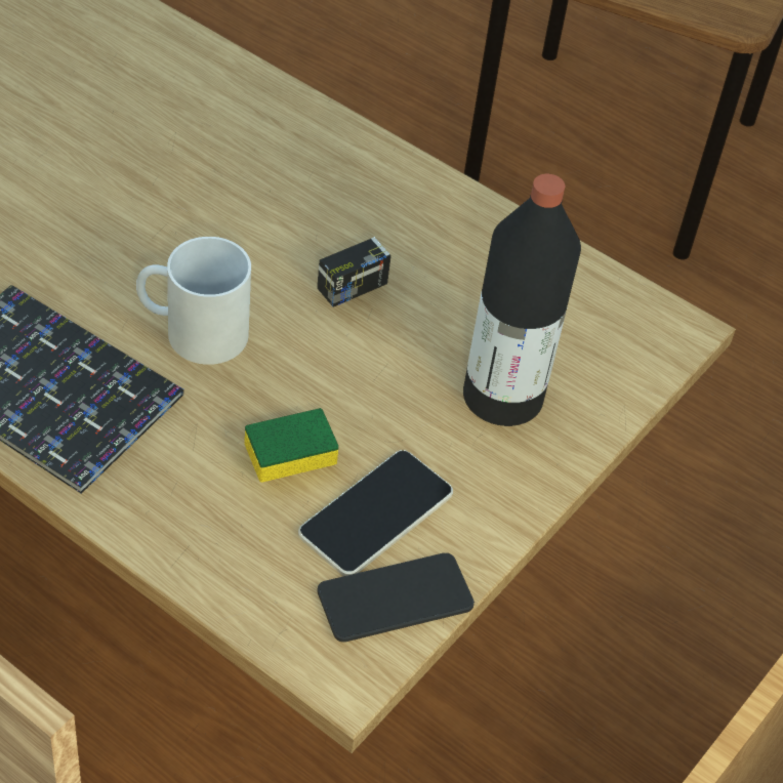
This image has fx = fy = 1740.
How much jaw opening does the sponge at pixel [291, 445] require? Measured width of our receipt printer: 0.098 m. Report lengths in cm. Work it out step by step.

Distance ≈ 180.7 cm
Edges: (285, 417), (298, 472)
Size in pixels = sqrt((298 - 285)^2 + (472 - 417)^2) = 57 px
True size = distance * size in pixels / focal length = 180.7 * 57 / 1740 = 5.9 cm
